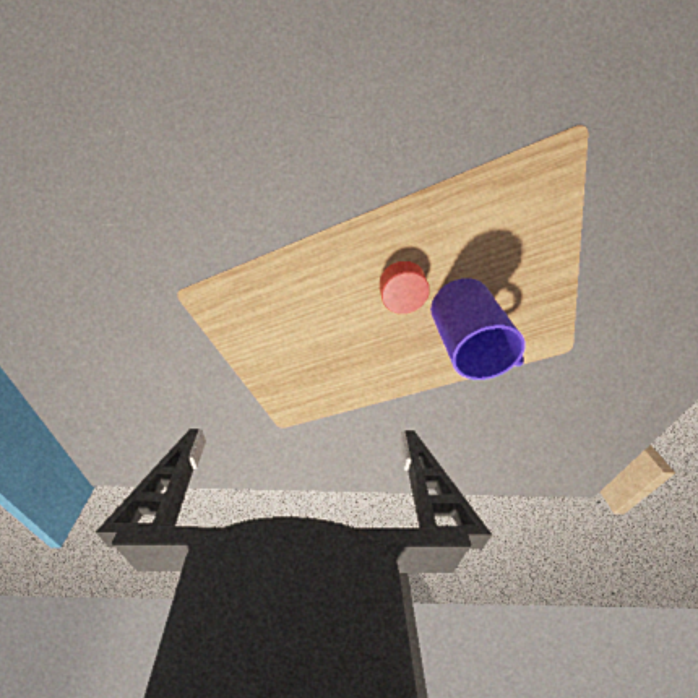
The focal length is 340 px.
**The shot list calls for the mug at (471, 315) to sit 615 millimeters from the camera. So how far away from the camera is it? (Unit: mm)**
~366 millimeters.

